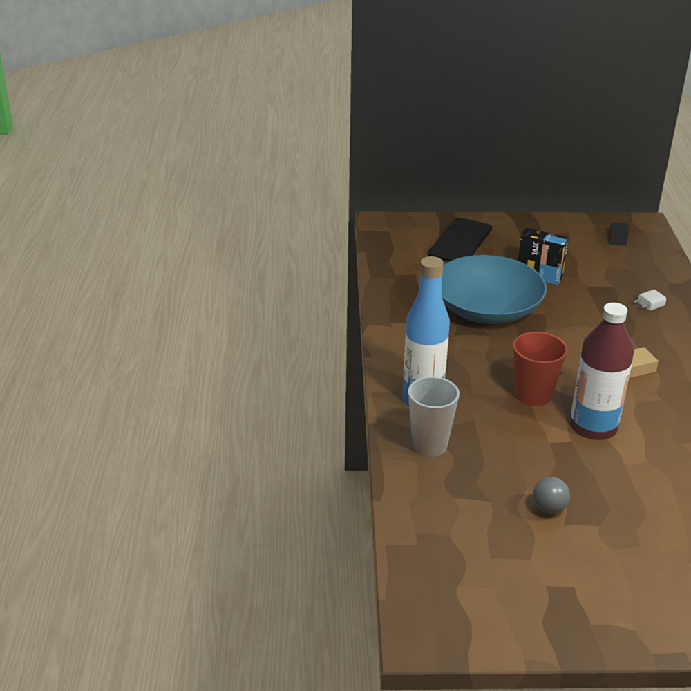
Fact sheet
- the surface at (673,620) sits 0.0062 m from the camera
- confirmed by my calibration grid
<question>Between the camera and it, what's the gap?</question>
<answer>I think there's been a mix-up: it looks like 1.24 m, not 0.0062 m.</answer>
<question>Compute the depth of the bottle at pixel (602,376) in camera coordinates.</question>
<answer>It's roughly 1.44 m from the lens.</answer>
